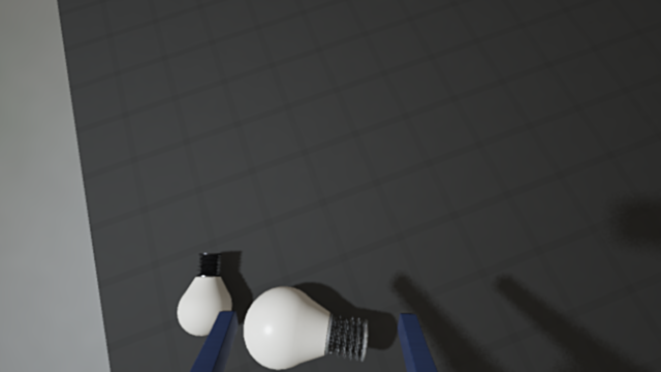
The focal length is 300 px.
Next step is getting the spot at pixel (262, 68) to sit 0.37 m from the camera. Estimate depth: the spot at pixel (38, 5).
The spot at pixel (38, 5) sits about 1.372 m away.
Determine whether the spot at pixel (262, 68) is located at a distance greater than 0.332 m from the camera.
nope
